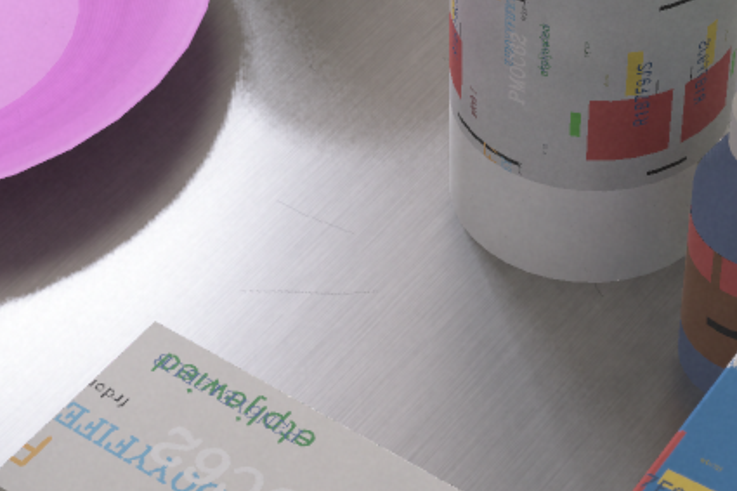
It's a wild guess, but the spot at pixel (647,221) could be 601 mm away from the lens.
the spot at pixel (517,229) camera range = 871 mm
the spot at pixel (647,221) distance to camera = 863 mm
